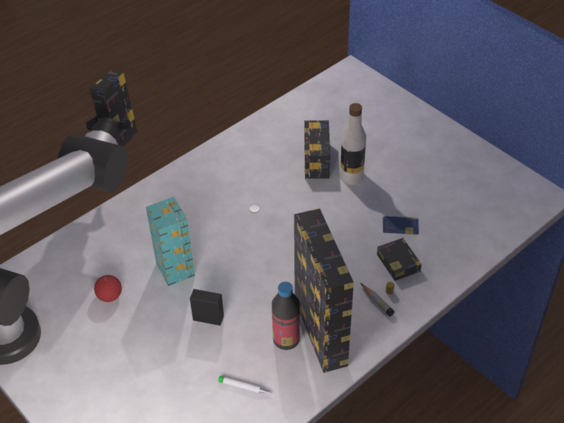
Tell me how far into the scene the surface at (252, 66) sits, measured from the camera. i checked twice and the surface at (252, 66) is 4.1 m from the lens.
4.1 m.
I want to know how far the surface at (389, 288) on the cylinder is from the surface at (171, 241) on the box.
0.5 m.
